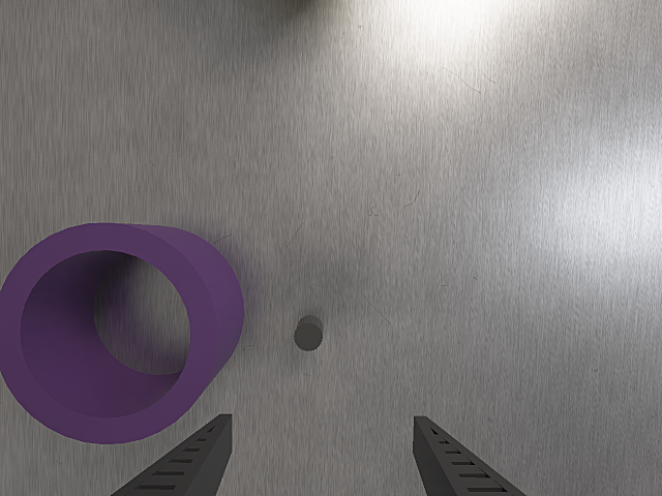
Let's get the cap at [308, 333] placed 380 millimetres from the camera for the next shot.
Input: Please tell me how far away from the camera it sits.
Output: Somewhere near 185 millimetres.
